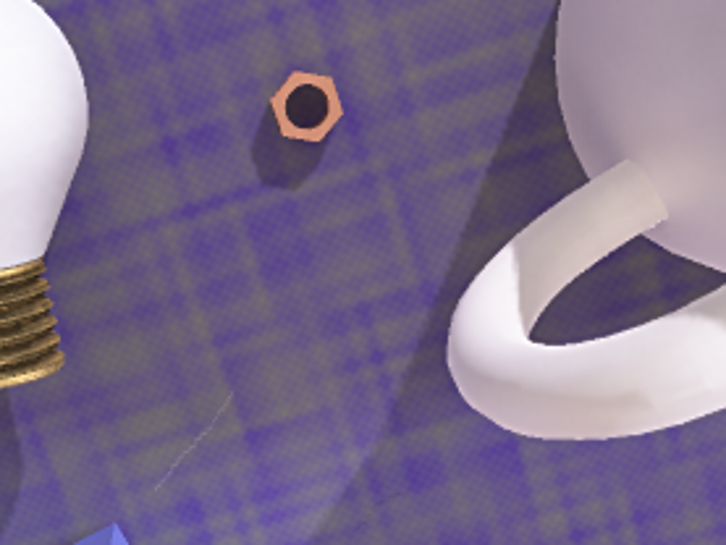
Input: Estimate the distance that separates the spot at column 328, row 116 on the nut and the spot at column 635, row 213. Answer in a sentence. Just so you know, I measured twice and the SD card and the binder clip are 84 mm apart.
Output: Going straight from the spot at column 328, row 116 on the nut to the spot at column 635, row 213 covers 47 mm.
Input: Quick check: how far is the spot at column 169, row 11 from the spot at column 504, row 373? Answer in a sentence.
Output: The vector from the spot at column 169, row 11 to the spot at column 504, row 373 has a length of 85 mm.
